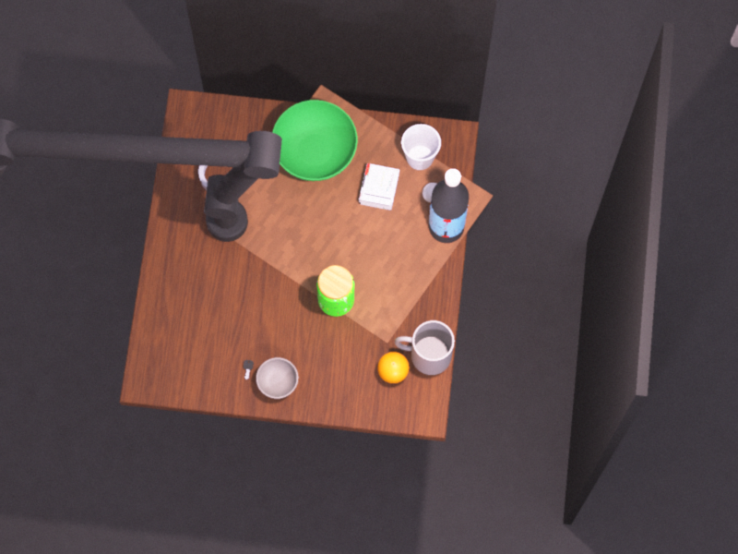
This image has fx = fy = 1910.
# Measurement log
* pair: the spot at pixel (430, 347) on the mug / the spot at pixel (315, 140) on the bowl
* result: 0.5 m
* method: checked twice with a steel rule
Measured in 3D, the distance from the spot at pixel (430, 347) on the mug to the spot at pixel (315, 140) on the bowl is 0.5 m.
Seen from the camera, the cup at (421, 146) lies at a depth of 3.9 m.
